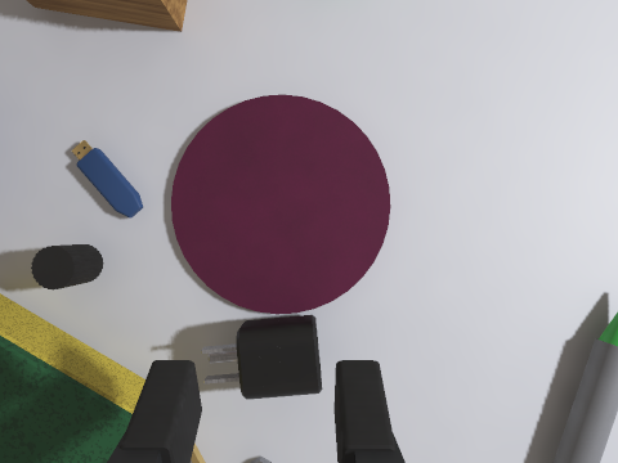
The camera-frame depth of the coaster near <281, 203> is 21.4 cm.
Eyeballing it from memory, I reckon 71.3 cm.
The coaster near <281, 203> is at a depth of 21.4 cm.
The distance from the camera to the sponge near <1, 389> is 17.9 cm.
